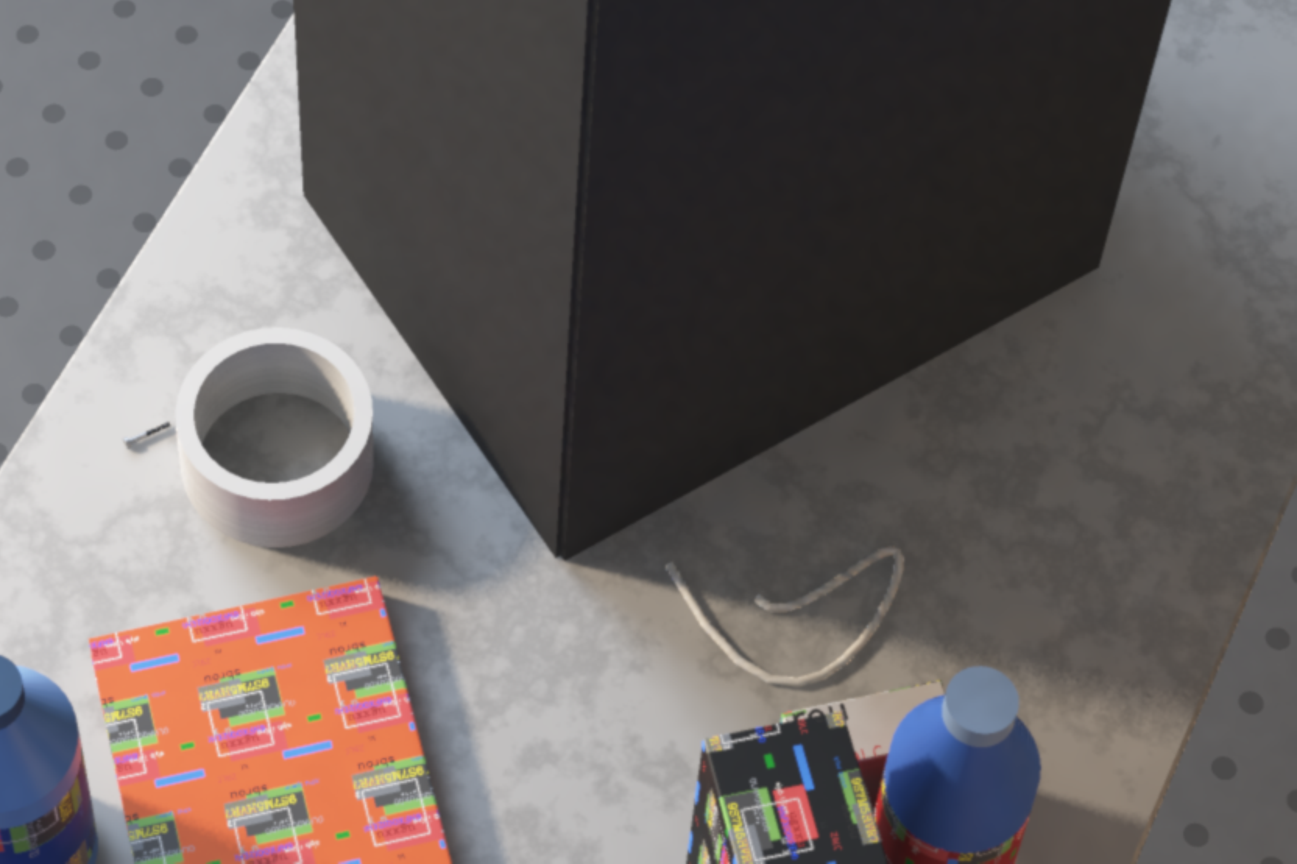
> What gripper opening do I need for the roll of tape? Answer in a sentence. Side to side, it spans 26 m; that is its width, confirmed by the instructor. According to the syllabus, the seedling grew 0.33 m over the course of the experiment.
Roughly 0.09 m. The 26 m figure must have the wrong number or unit.
